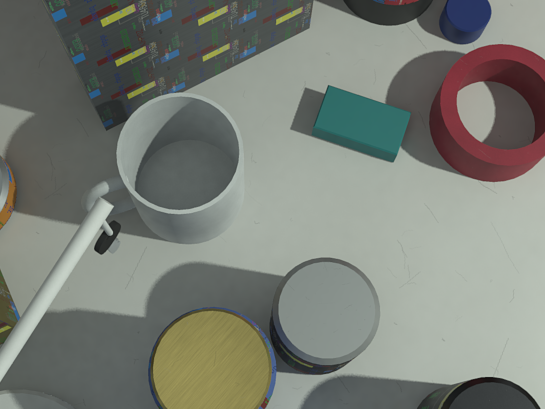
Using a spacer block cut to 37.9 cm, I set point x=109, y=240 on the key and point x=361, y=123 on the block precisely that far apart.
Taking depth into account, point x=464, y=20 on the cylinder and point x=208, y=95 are 28.4 cm apart.
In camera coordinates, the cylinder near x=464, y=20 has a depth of 99.2 cm.
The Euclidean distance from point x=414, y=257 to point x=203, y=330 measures 28.6 cm.
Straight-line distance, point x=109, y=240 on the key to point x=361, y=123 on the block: 37.9 cm.
